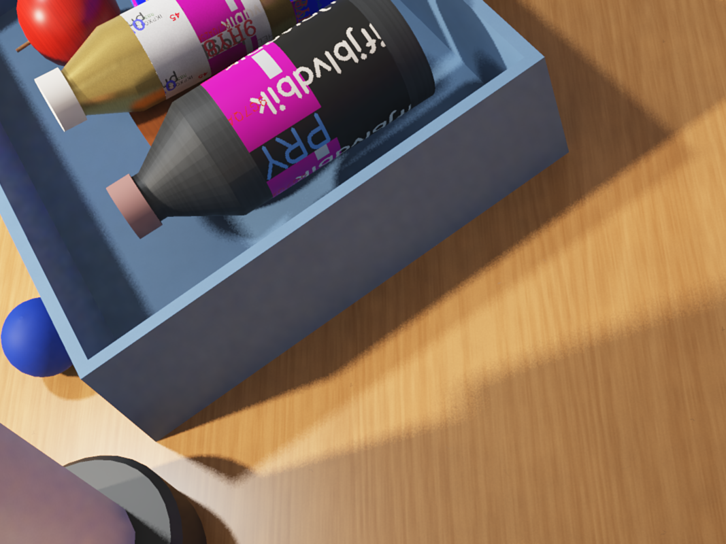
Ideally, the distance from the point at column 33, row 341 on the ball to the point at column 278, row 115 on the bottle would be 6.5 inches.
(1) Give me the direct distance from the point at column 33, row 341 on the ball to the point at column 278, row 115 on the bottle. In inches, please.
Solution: 7 inches.
